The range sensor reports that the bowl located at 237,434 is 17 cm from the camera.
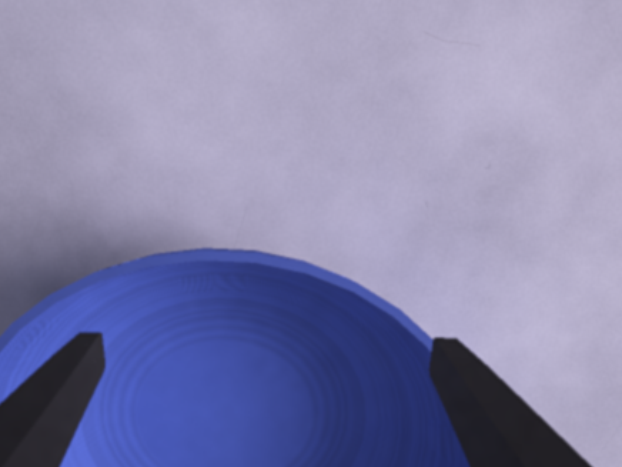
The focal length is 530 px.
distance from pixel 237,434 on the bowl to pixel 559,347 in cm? 10.7
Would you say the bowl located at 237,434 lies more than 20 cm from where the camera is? no
